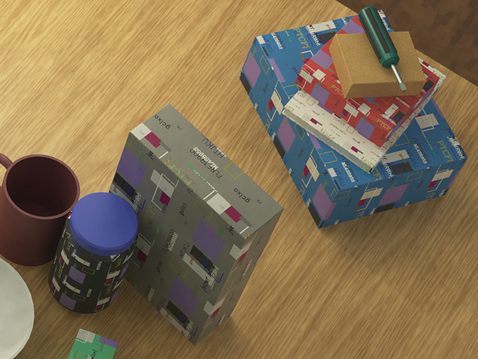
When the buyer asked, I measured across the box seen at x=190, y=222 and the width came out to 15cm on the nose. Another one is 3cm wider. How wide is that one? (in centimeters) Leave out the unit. 18
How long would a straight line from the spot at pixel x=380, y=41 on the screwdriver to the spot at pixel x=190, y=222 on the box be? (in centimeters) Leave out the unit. 28
